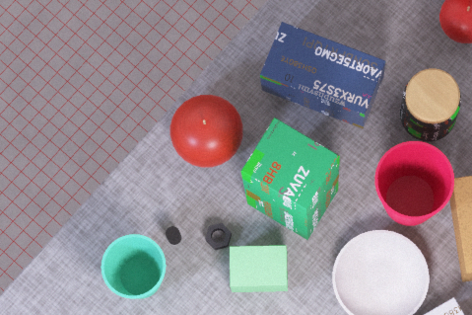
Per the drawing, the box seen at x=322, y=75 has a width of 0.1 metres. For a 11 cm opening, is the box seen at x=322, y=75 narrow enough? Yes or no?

Yes.

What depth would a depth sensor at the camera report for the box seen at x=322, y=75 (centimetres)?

~253 cm.

